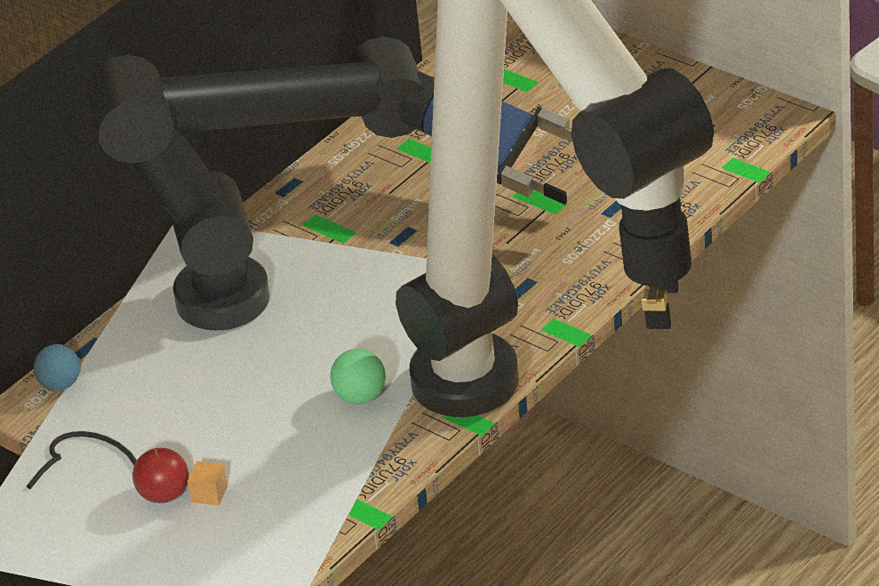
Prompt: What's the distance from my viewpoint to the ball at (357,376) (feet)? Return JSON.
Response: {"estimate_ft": 13}

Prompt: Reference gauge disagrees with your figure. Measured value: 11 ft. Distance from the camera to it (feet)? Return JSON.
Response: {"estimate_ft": 11}

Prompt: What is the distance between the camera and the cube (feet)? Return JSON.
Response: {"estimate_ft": 10.7}

